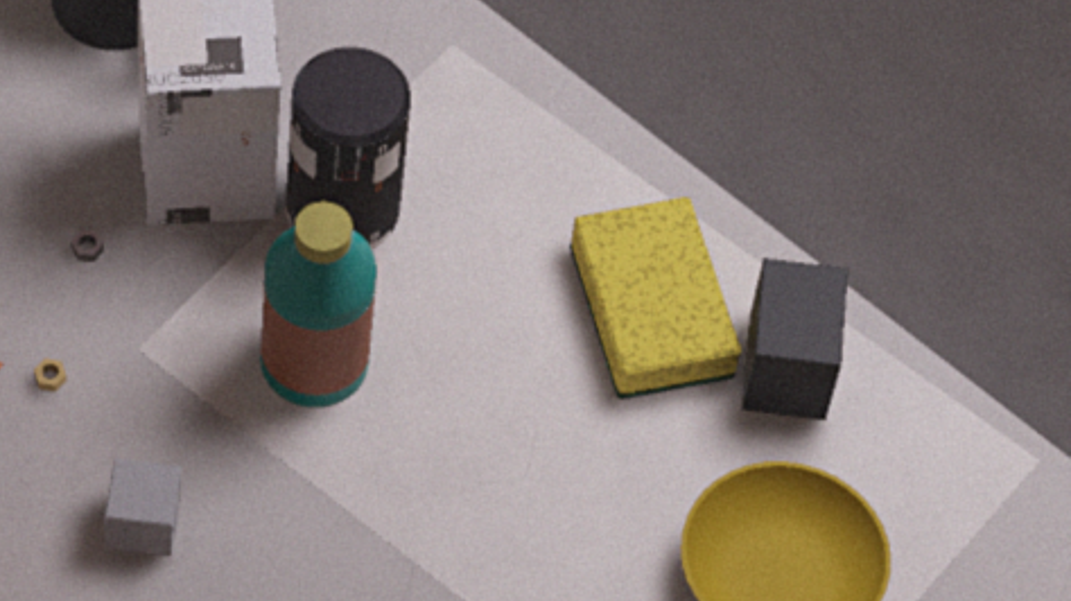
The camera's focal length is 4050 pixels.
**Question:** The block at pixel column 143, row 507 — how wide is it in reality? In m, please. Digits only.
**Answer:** 0.04

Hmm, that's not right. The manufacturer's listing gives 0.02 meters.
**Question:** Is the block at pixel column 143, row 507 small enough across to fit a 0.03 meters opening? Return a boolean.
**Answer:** True

